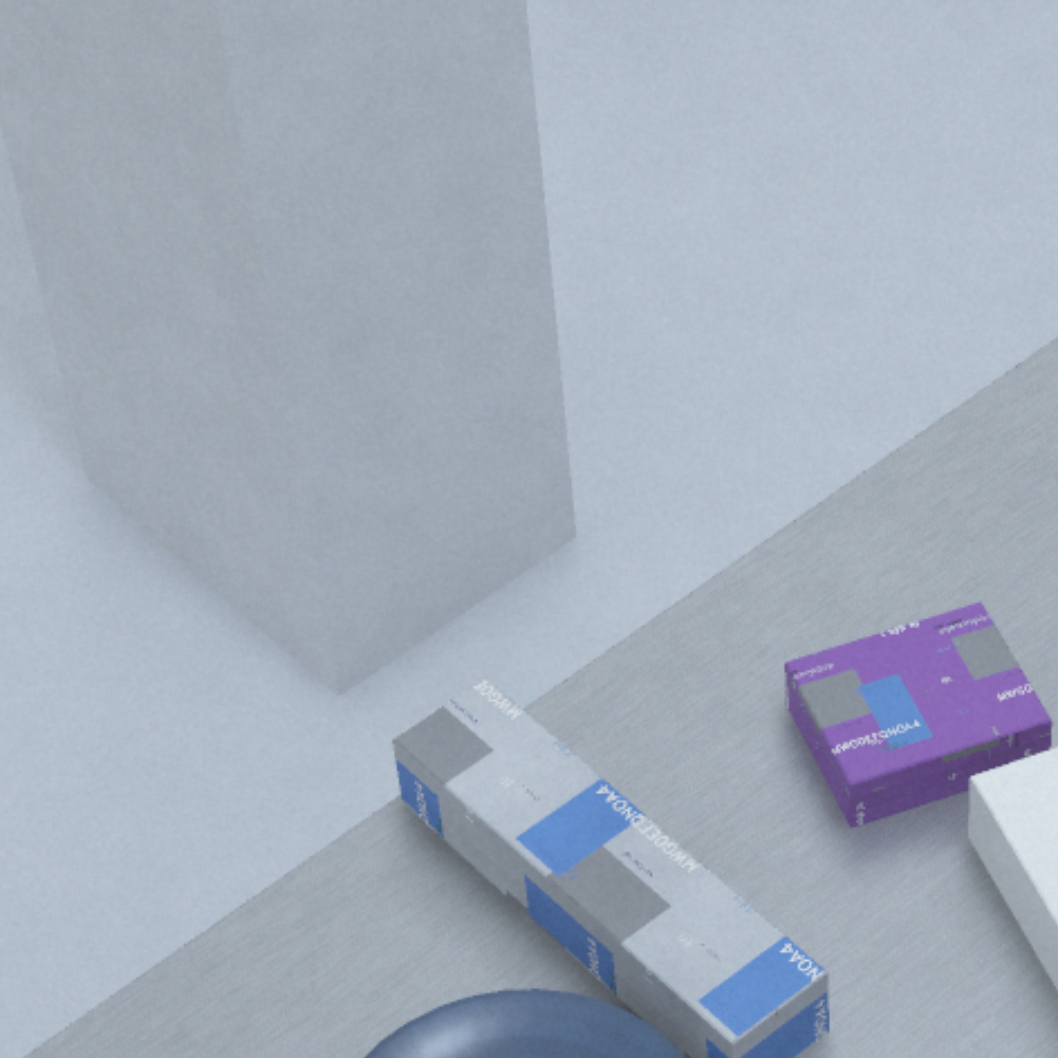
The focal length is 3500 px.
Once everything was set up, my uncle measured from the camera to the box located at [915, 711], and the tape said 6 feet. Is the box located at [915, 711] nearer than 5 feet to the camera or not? no
